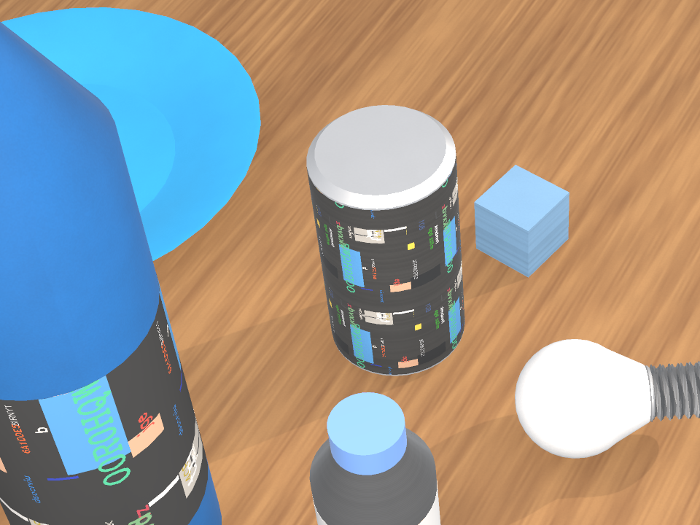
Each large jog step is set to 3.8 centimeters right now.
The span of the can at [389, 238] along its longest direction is 13.2 centimeters.
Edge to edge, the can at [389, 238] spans 6.4 centimeters.
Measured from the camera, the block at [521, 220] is 74.4 centimeters away.
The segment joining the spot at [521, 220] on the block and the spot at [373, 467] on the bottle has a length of 21.2 centimeters.
